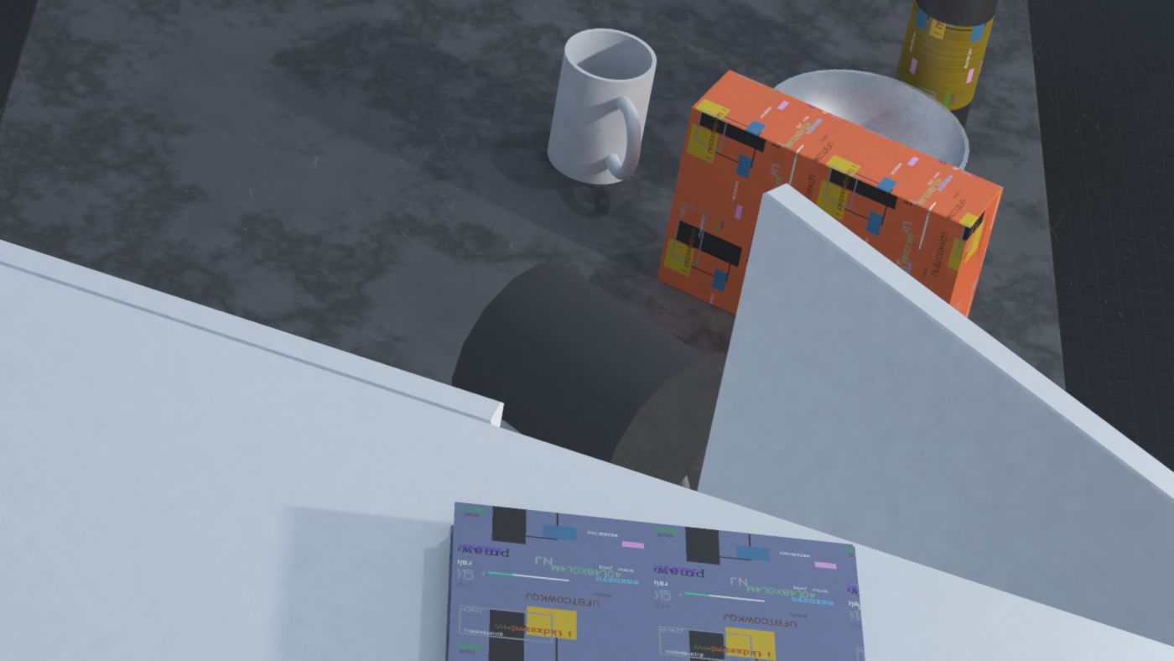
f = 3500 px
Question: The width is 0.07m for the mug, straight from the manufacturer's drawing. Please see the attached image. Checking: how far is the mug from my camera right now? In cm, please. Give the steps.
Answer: True size ≈ 7.0 cm (as stated)
Opposite edges: (556, 98), (645, 114)
Size in pixels = √((645 - 556)² + (114 - 98)²) = 90 px
Depth = focal length · true size / size in pixels = 3500 · 7.0 / 90 = 272.2 cm
